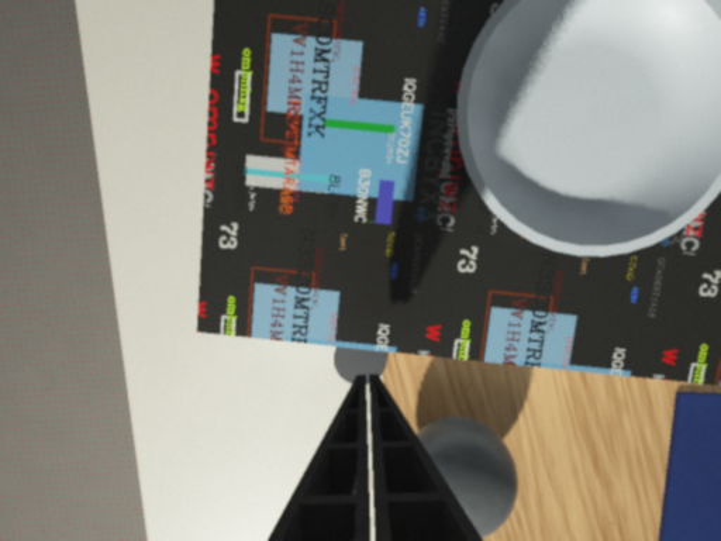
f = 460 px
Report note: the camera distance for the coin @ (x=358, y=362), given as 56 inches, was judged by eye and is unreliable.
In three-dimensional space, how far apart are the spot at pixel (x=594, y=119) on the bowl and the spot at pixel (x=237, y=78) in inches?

4.5 inches.

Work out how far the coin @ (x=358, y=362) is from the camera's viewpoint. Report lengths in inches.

7.5 inches.

